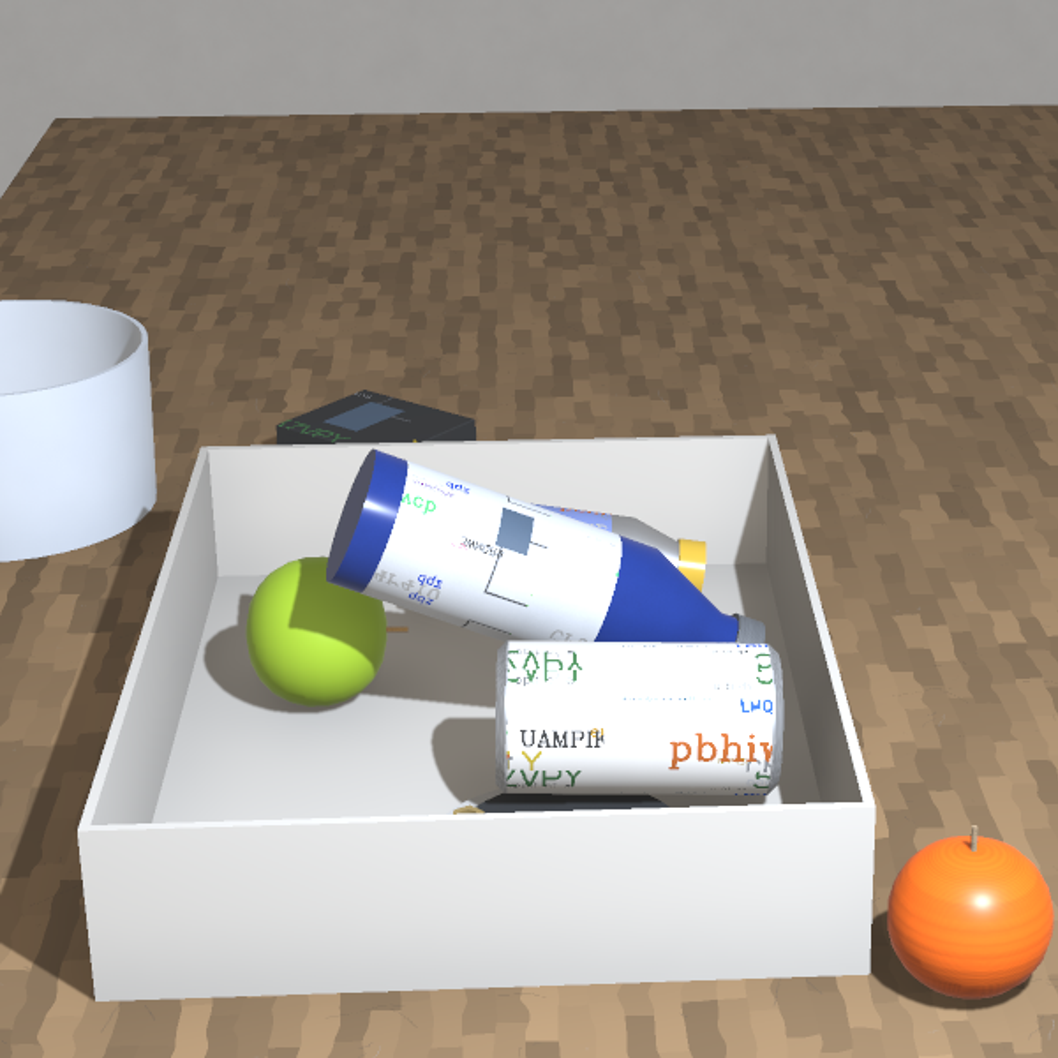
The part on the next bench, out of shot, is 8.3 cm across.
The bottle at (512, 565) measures 5.7 cm across.
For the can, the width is 6.5 cm.
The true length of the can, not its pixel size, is 12.1 cm.
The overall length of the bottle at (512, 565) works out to 18 cm.
